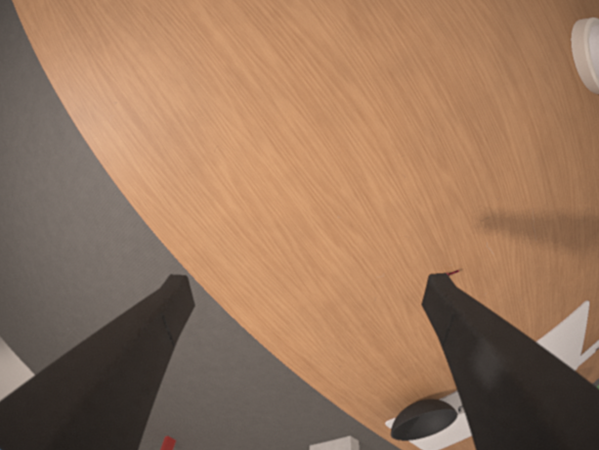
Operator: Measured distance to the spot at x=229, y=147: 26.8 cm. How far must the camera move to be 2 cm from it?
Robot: 24.8 cm
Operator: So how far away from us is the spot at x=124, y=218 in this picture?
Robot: 133.6 cm
